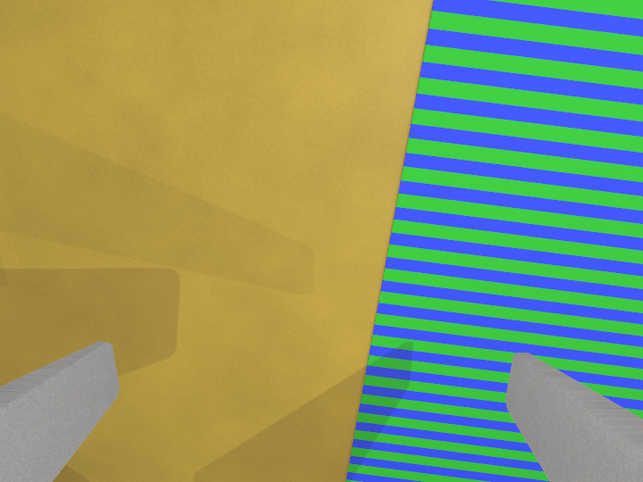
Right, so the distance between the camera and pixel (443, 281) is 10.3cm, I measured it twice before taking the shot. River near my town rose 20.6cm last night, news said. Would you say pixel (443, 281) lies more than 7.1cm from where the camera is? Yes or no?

Yes

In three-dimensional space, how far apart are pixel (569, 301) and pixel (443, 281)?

I get 4cm.

